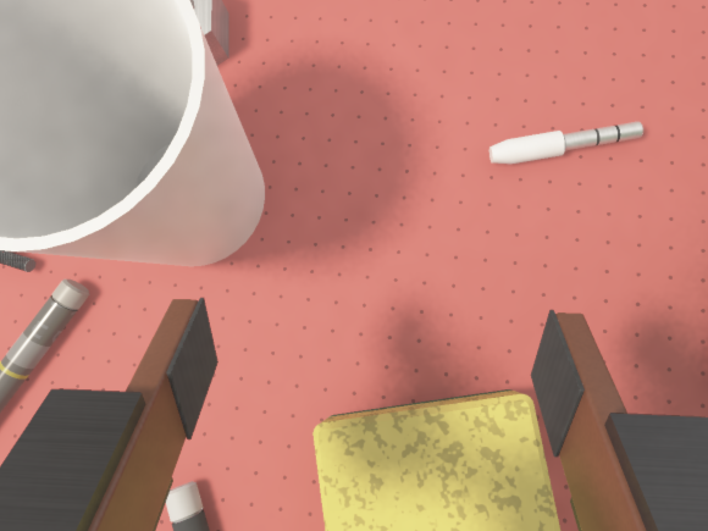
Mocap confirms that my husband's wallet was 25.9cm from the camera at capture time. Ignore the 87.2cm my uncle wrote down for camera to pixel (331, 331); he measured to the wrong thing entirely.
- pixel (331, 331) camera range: 20.2cm
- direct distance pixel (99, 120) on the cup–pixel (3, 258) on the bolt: 7.6cm
